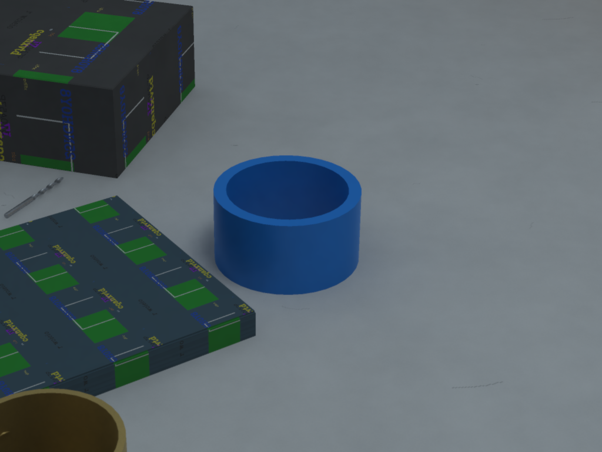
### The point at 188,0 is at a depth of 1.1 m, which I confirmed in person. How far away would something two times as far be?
2.2 m

